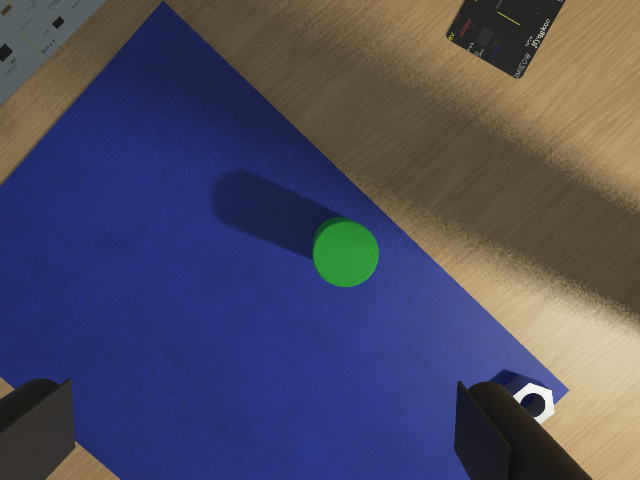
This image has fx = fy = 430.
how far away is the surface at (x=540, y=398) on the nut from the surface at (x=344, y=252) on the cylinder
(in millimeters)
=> 173mm
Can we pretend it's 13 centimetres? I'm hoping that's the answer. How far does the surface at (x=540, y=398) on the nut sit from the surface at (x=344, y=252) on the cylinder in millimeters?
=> Close to 173mm.
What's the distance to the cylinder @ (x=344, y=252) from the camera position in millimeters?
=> Maybe 212mm.
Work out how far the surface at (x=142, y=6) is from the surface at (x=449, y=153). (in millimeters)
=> I'd say 210mm.
